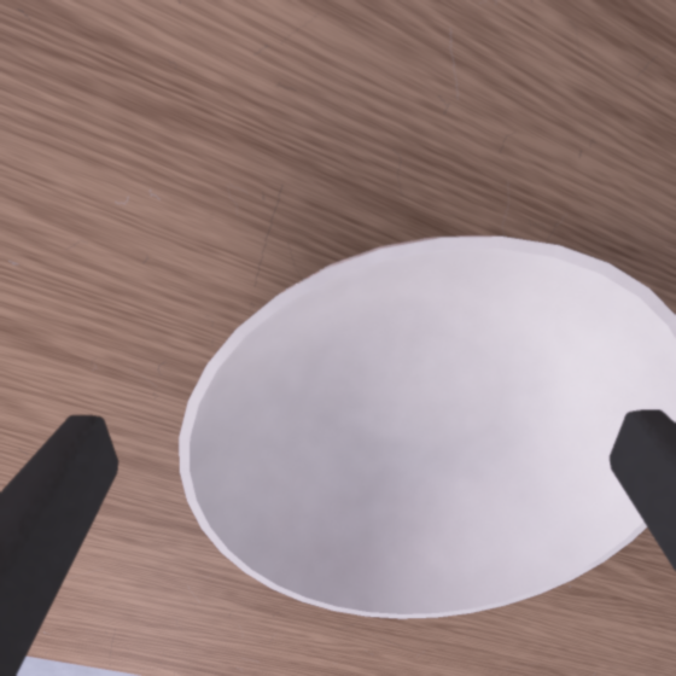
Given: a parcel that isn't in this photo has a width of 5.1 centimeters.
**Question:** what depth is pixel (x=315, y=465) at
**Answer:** Roughly 20 centimeters.

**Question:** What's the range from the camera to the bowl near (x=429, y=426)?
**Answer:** Roughly 19.5 centimeters.

